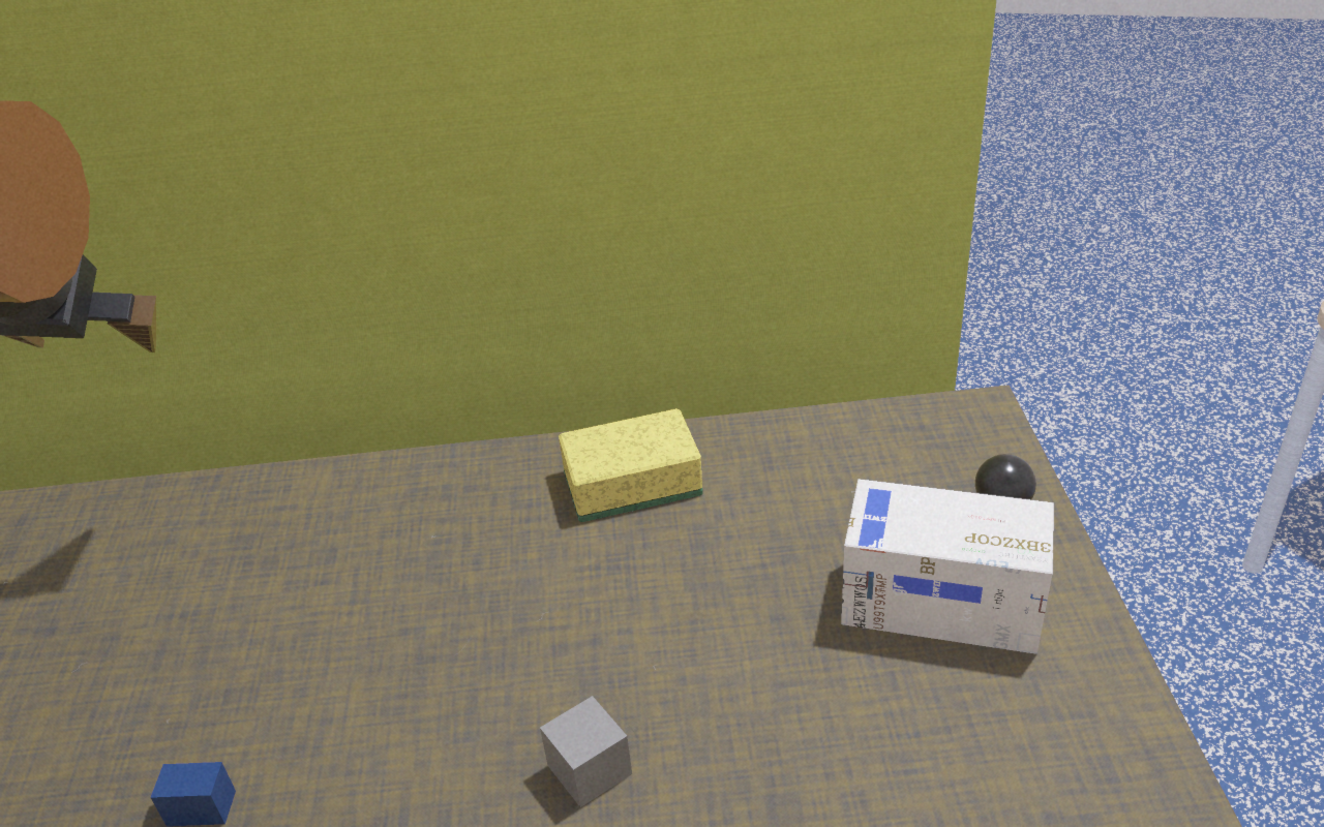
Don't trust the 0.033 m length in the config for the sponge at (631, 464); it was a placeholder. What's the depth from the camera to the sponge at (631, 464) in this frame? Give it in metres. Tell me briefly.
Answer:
Depth: 0.887 m.
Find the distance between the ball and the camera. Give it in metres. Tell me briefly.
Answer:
0.851 m, roughly.
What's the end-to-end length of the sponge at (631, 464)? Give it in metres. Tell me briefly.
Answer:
About 0.1 m, I think.
